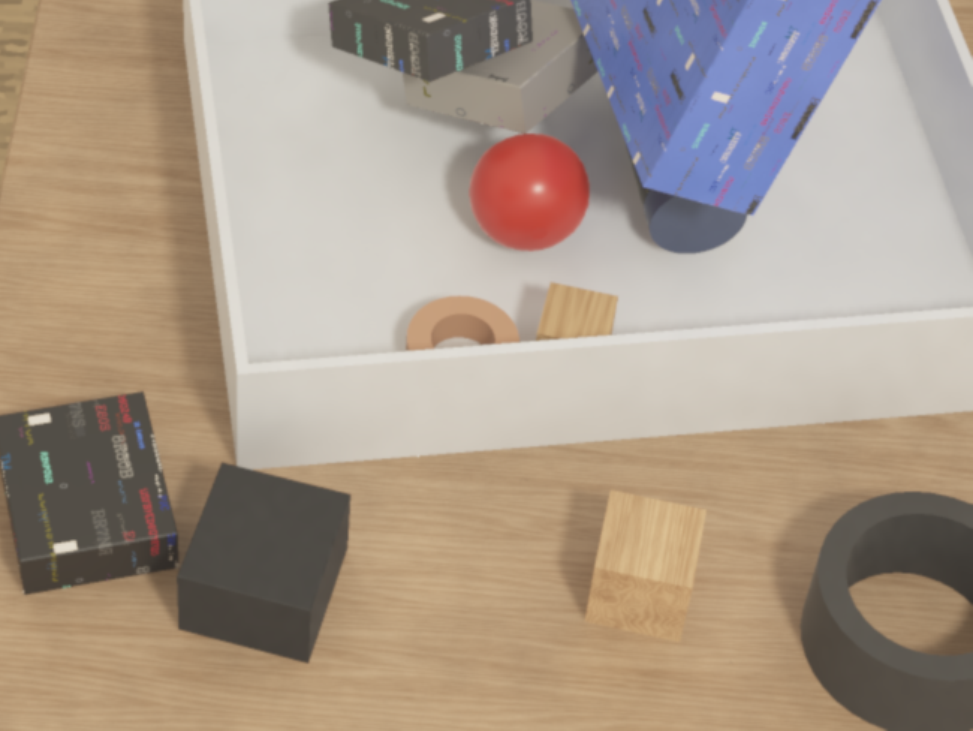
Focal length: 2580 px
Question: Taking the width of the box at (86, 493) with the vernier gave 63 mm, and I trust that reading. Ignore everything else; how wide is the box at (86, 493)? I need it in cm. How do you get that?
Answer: Real span = 6.3 cm (your figure)
So the width is 6.3 cm.
